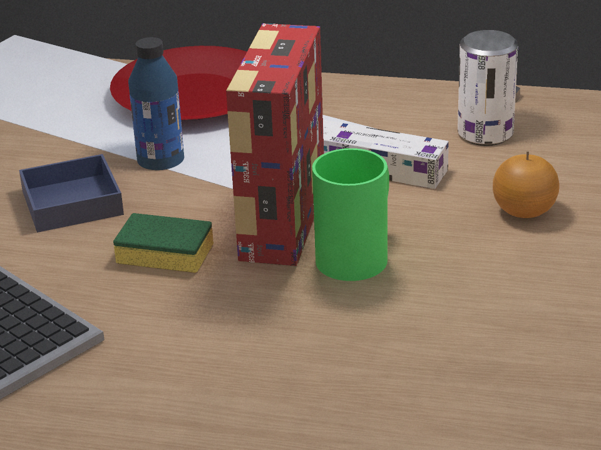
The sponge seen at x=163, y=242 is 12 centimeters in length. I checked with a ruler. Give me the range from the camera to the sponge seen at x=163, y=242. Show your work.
Real size: about 12.0 cm (given)
Edges: (115, 237), (210, 247)
Size in pixels = sqrt((210 - 115)^2 + (247 - 237)^2) = 96 px
Focal length: about 1400 px
Depth = focal length * real size / size in pixels = 1400 * 12.0 / 96 = 175.0 cm
